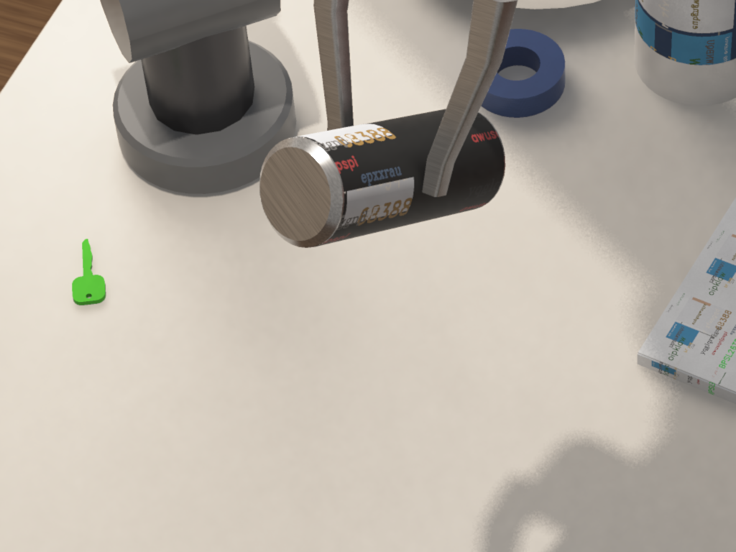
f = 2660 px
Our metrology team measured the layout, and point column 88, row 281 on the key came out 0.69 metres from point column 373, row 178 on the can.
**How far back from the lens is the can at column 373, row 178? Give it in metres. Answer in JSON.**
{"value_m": 1.72}

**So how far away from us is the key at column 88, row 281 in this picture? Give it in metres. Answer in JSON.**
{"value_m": 2.36}

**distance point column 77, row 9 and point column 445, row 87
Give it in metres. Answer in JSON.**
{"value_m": 0.38}

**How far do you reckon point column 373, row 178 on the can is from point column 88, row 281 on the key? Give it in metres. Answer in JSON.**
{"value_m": 0.69}

